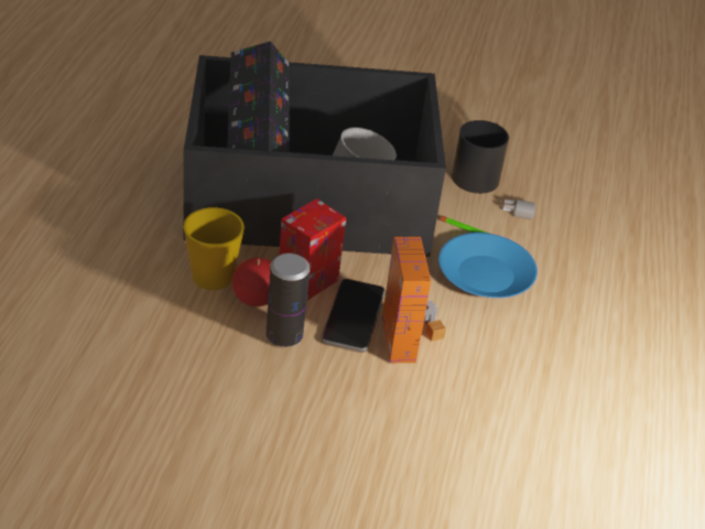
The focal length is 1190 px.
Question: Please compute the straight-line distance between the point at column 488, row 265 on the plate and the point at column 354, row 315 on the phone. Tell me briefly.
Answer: Close to 25cm.

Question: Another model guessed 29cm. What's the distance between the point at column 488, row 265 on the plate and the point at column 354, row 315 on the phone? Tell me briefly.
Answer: Estimated: 25cm.

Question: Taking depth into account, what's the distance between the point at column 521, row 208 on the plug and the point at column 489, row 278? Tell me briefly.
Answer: Straight line: 17cm.

